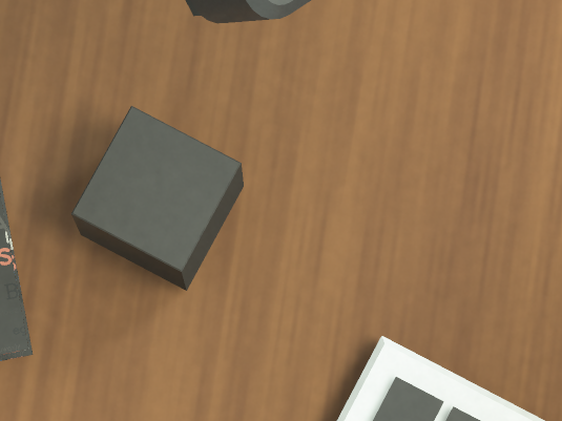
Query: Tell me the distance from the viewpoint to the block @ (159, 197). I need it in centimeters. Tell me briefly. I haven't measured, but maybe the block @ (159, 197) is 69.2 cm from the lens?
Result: It's roughly 79.8 cm from the lens.
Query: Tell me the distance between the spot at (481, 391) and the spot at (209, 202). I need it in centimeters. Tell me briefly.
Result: About 9.9 cm.
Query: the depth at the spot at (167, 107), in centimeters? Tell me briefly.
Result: About 84.1 cm.
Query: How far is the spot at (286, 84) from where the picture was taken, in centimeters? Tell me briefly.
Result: It's about 84.2 cm away.
